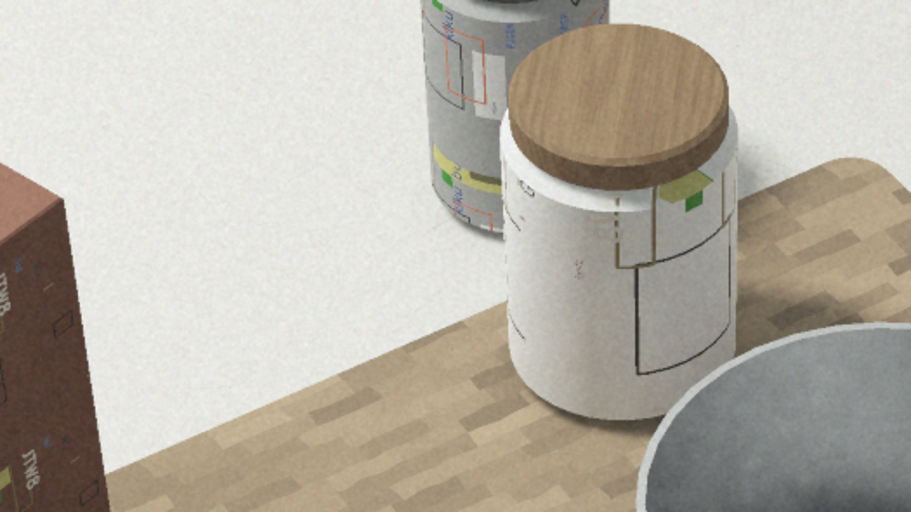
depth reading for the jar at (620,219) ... 1.38 metres
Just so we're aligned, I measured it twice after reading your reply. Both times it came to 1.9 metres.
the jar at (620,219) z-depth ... 1.9 metres
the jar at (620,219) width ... 0.11 metres
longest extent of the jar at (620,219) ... 0.2 metres
